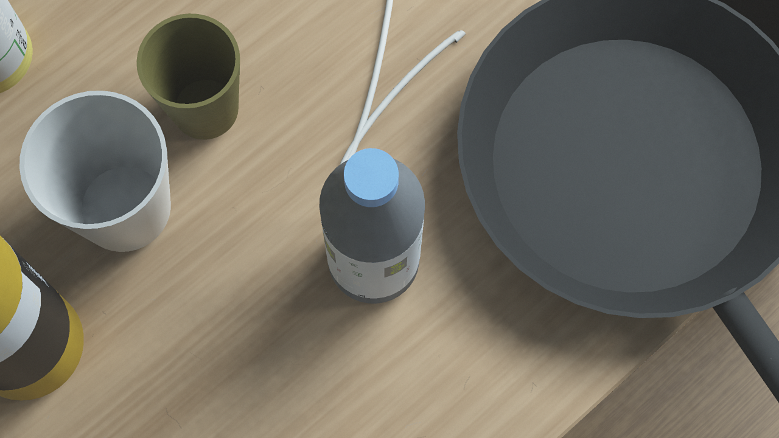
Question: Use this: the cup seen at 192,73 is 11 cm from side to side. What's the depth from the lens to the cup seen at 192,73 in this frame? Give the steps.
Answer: Actual size ≈ 11.0 cm, as given
Edges: (157, 24), (236, 117)
Apparent size = sqrt((236 - 157)^2 + (117 - 24)^2) = 122 px
Focal length ≈ 1270 px
Distance from the camera = focal length * actual size / apparent size = 1270 * 11.0 / 122 = 114.5 cm
